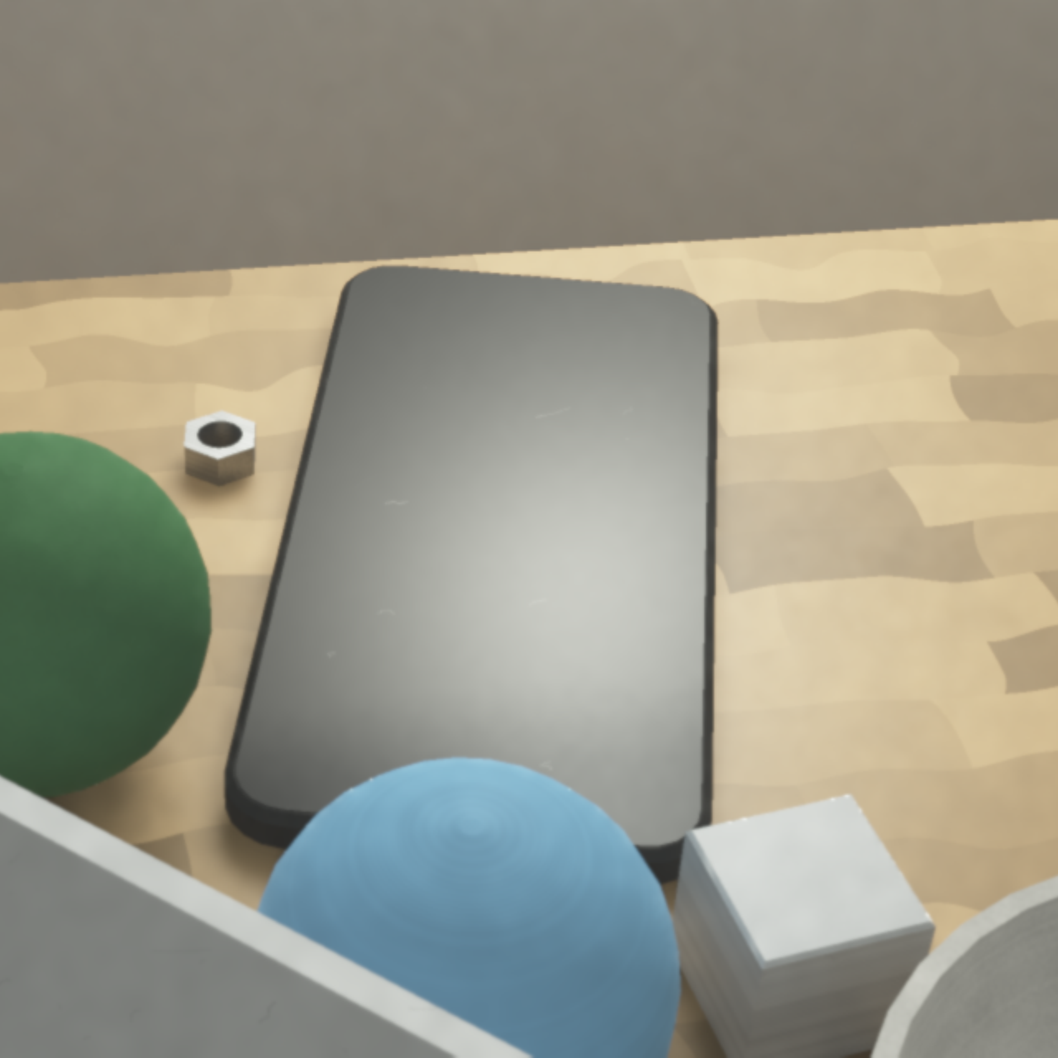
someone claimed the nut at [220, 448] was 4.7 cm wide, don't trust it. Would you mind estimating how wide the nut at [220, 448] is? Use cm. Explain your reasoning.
Distance from the camera ≈ 42.1 cm
Edges: (185, 448), (255, 448)
Size in the image = 255 - 185 = 70 px
Focal length ≈ 2280 px
True size = distance from the camera * size in the image / focal length = 42.1 * 70 / 2280 = 1.3 cm
